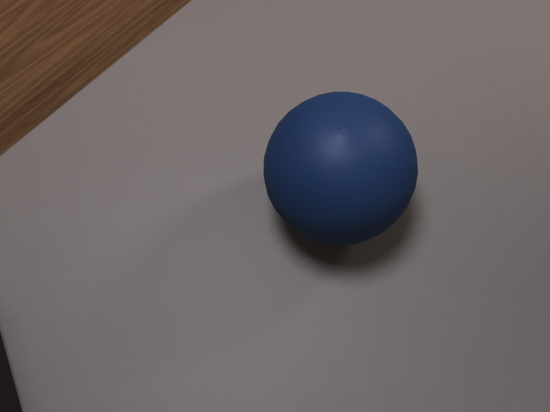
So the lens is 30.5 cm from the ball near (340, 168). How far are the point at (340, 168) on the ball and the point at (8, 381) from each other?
20.1 cm.
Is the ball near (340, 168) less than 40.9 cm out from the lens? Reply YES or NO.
YES.
